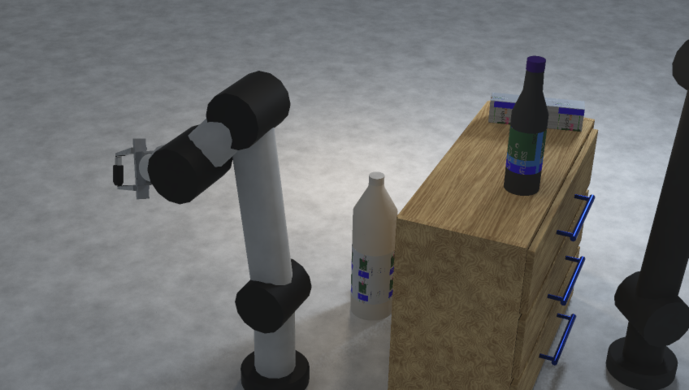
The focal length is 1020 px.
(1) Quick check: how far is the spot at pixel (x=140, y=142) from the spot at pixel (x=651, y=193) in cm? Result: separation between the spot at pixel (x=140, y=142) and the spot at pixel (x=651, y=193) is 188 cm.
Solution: 188 cm.
